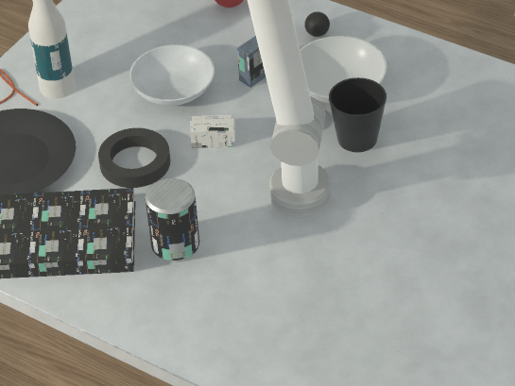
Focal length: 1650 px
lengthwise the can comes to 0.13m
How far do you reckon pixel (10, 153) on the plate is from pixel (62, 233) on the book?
0.24m
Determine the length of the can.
0.13m
